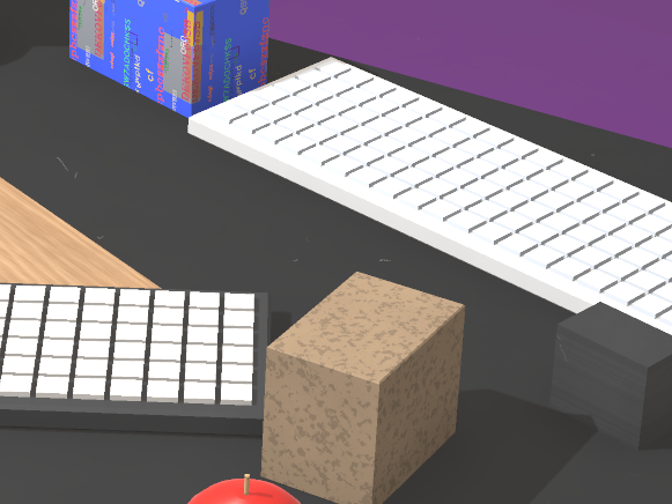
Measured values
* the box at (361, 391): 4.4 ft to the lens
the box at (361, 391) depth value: 4.4 ft.
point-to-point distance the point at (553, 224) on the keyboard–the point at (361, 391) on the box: 0.9 ft.
